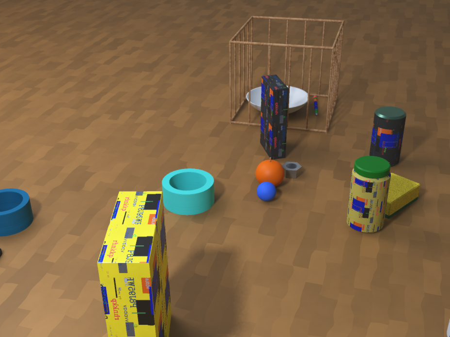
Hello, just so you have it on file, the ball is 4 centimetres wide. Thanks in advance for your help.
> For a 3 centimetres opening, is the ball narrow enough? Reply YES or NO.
NO.
